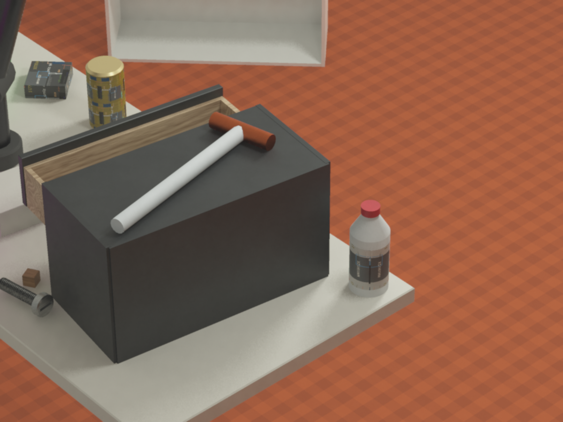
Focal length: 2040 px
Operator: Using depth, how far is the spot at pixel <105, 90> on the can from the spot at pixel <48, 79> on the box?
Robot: 0.19 m
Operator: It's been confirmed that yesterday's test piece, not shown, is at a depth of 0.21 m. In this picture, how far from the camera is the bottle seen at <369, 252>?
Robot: 3.14 m
